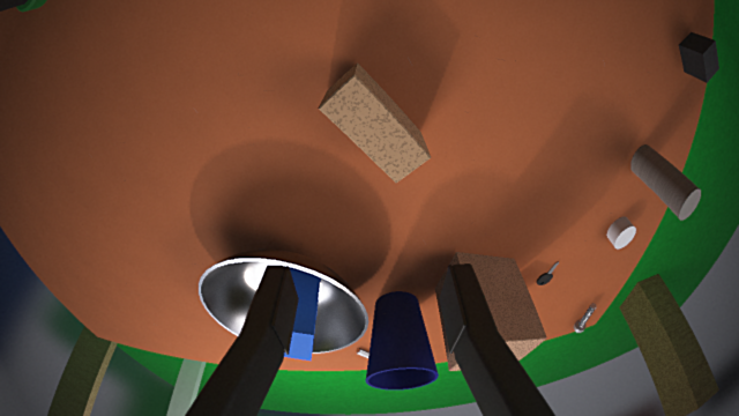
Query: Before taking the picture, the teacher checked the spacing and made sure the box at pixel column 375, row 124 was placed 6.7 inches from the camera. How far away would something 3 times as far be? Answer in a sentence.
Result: It works out to 20.1 inches.
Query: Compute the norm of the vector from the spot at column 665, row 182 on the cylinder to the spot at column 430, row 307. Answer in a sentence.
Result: The distance from the spot at column 665, row 182 on the cylinder to the spot at column 430, row 307 is 12.9 inches.
